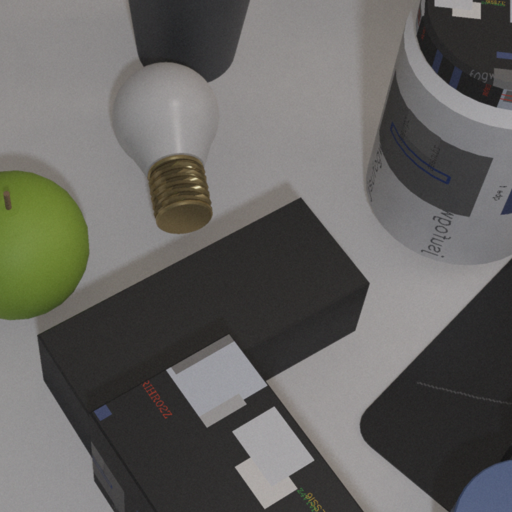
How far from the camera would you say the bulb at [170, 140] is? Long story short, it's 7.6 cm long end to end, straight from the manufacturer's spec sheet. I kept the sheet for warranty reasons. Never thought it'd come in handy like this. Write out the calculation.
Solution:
Real span = 7.6 cm (as stated)
Endpoints: (165, 62), (165, 231)
Apparent span = 231 - 62 = 169 px
Focal length ≈ 1300 px
Distance = focal length * real span / apparent span = 1300 * 7.6 / 169 = 58.5 cm
